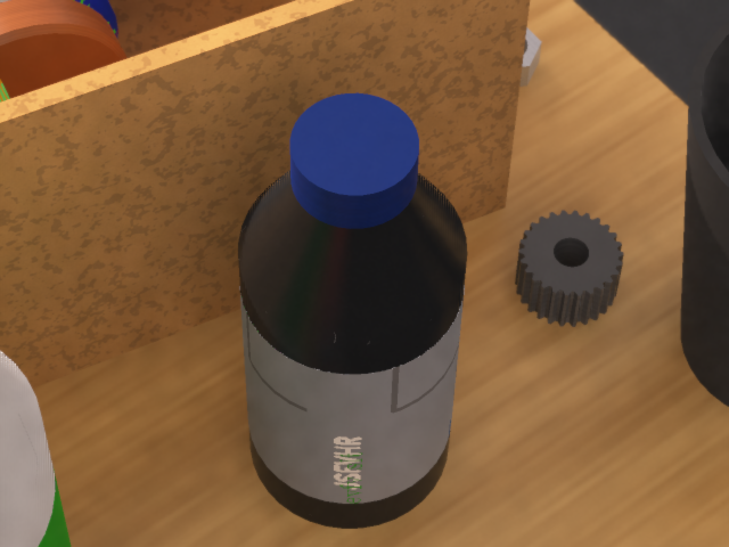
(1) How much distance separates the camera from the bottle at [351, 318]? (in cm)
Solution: Approximately 49.6 cm.
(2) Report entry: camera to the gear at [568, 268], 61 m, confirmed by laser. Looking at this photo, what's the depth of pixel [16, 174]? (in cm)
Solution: Somewhere near 52.3 cm.
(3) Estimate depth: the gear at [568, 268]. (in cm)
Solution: About 60.9 cm, going by the photo. Is 61 m a typo?
